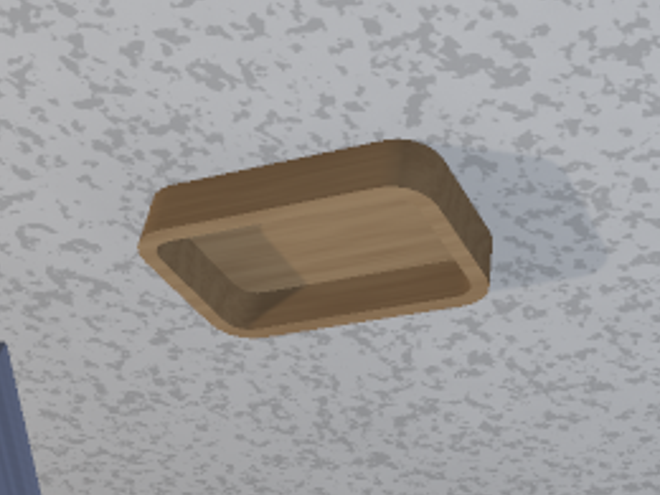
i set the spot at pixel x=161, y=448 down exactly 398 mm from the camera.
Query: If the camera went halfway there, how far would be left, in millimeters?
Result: 199 mm
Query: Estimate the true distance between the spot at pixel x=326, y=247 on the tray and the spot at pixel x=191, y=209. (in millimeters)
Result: 36 mm
